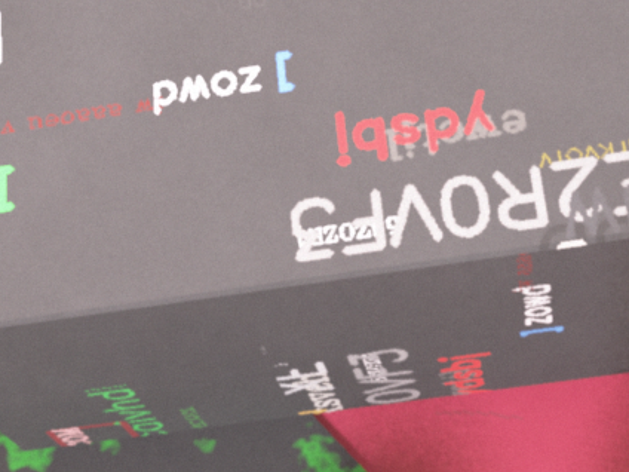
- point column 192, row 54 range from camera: 10.7 inches
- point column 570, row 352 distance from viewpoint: 11.7 inches
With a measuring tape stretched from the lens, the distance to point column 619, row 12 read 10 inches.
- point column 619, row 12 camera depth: 10 inches
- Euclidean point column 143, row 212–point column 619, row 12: 3.4 inches
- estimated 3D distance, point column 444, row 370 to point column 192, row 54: 3.1 inches
